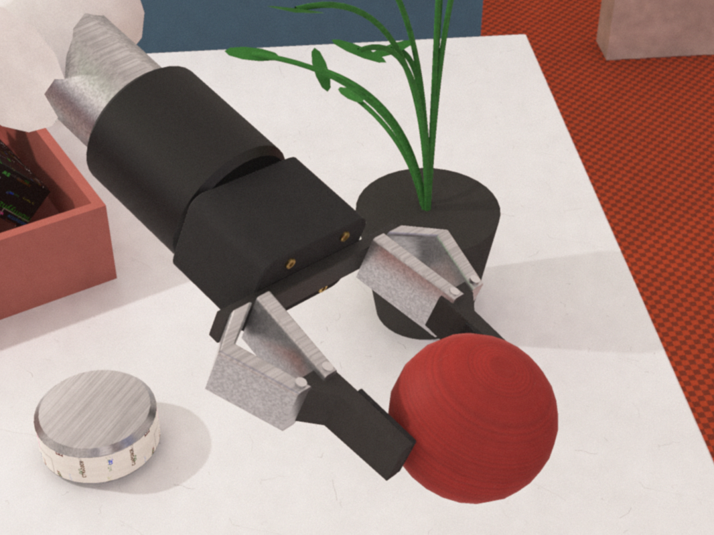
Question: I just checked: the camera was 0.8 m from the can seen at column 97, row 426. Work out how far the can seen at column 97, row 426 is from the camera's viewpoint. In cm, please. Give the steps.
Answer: Depth: about 80.0 cm (from the question)
There's nothing to calculate: the depth is 80.0 cm.
